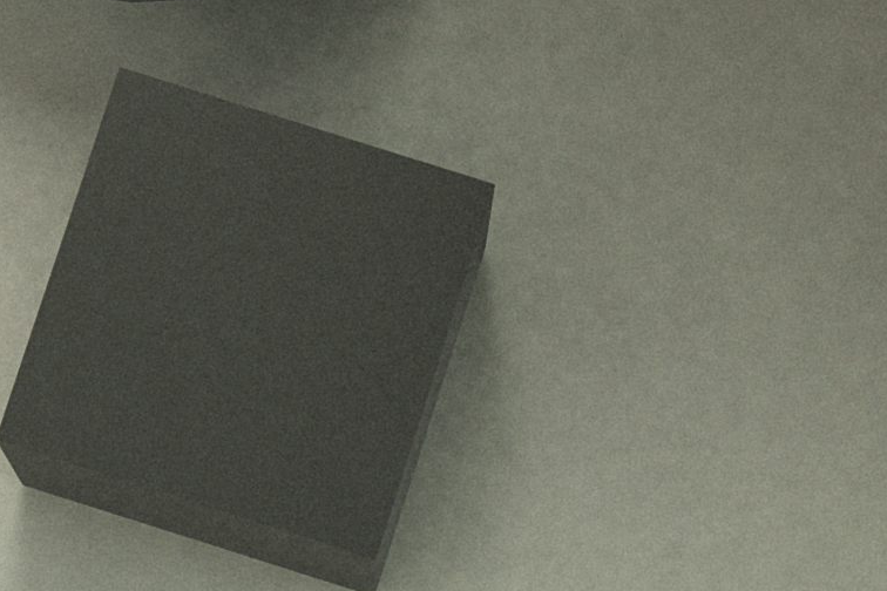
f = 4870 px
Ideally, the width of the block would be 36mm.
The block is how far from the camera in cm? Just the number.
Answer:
48.6
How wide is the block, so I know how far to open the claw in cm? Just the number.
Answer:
4
